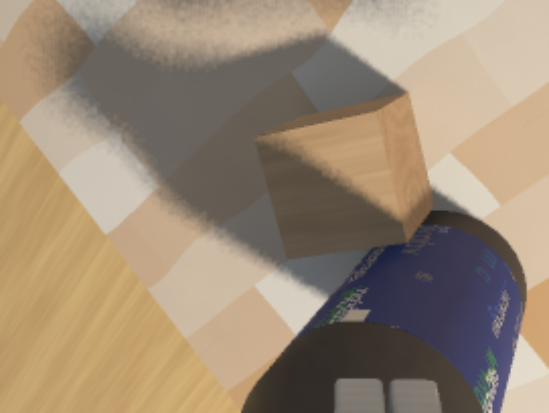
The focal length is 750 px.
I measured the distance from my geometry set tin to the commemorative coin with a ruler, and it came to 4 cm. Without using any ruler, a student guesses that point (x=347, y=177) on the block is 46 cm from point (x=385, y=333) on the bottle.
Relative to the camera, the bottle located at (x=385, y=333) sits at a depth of 15 cm.
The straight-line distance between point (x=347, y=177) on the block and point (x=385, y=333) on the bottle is 6 cm.
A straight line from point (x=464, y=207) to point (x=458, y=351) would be 8 cm long.
